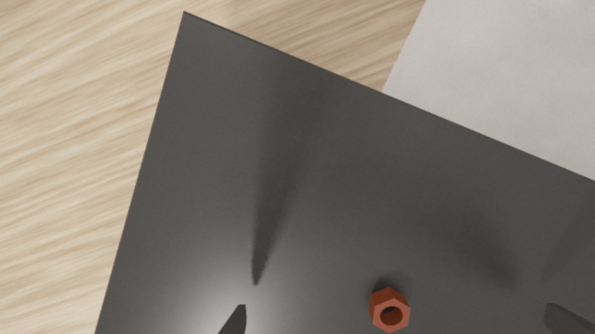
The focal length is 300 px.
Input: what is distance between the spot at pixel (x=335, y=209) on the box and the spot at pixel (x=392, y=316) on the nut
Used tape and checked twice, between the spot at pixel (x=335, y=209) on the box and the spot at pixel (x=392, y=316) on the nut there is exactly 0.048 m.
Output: 0.048 m.
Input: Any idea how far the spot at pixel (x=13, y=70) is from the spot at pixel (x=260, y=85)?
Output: 0.161 m.
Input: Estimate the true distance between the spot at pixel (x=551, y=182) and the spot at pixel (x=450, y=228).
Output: 0.037 m.
